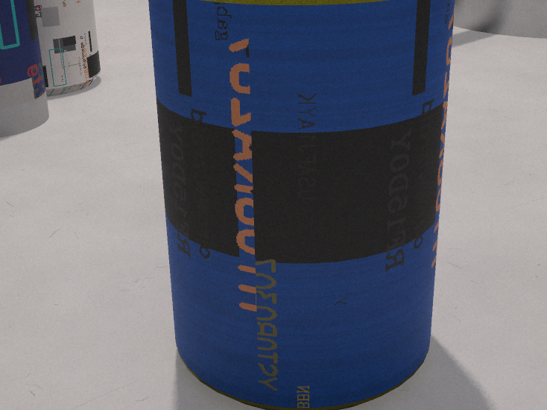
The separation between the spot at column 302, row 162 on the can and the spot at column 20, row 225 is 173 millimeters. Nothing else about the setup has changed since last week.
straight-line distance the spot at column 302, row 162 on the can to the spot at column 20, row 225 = 173 millimeters
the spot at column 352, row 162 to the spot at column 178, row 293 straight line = 64 millimeters
